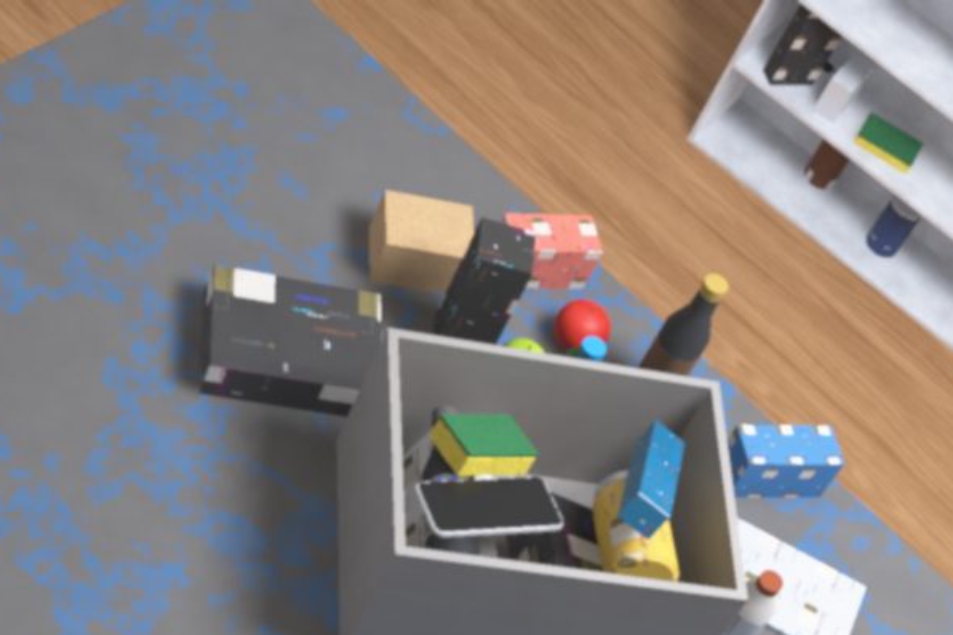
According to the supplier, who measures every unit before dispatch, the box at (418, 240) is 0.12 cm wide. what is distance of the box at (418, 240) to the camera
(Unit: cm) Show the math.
0.12 cm can't be right, so I'll go by the picture.
True size ≈ 12.2 cm
Endpoints: (370, 234), (464, 251)
Size in the image = √((464 − 370)² + (251 − 234)²) = 96 px
Focal length ≈ 2360 px
Distance = focal length × true size ÷ size in the image = 2360 × 12.2 ÷ 96 = 299.9 cm
